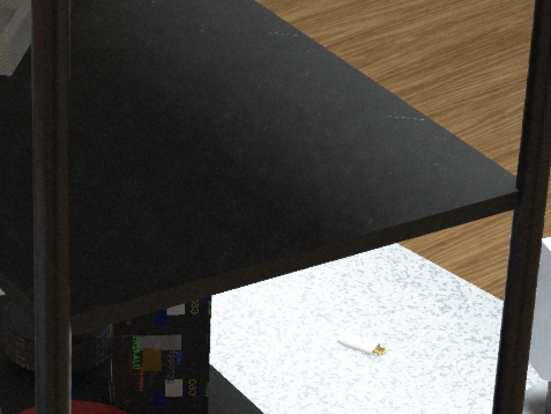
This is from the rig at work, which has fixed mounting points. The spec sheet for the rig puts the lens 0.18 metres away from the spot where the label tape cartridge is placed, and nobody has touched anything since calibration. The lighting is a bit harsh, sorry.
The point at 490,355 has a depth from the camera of 1.8 metres.
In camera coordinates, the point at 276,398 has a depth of 1.8 metres.
